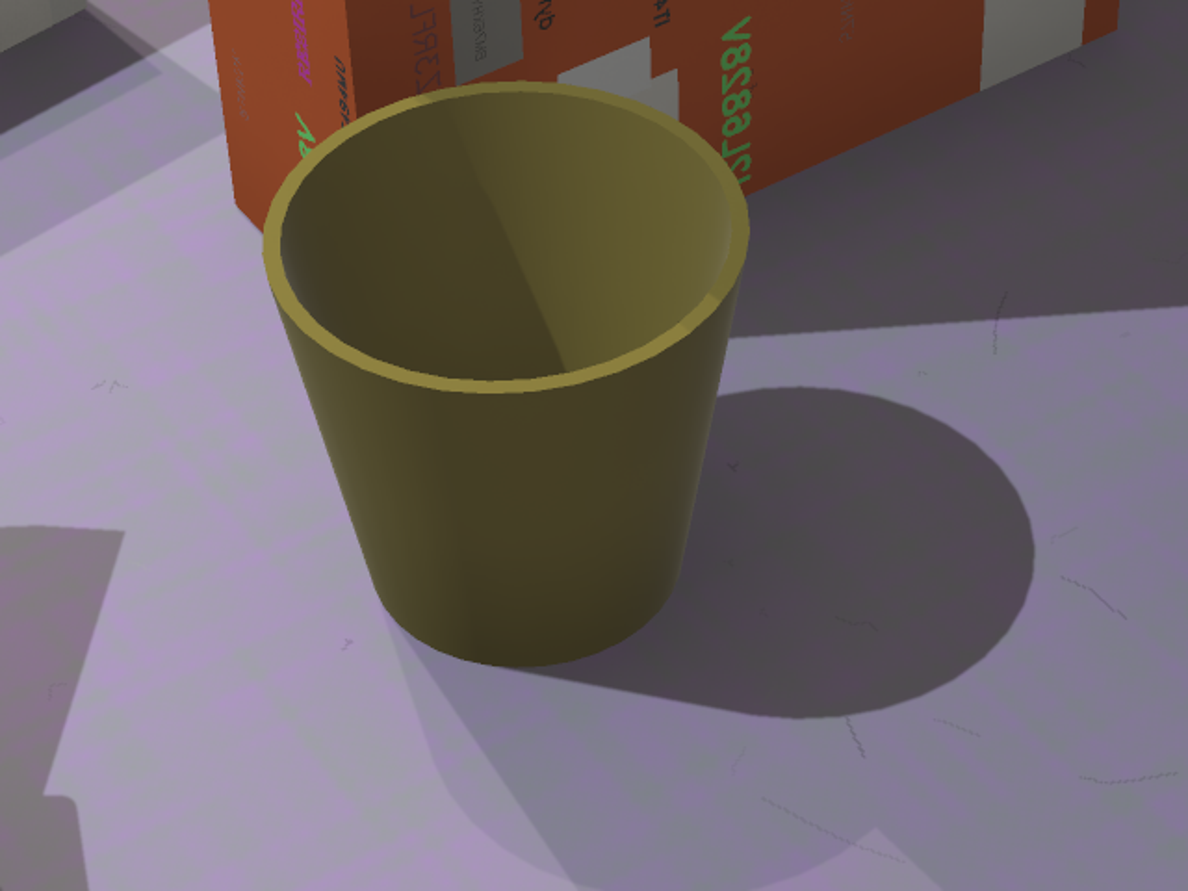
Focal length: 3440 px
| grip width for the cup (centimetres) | 7.5 |
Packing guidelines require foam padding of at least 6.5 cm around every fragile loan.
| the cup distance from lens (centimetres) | 62.8 |
